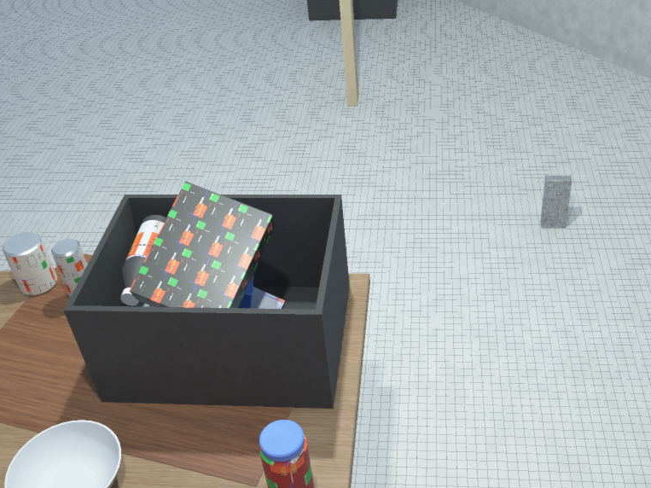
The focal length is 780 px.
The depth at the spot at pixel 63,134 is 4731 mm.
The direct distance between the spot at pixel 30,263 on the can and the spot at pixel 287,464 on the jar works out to 989 mm.
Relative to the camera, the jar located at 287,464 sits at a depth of 1418 mm.
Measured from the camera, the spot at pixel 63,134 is 4731 mm away.
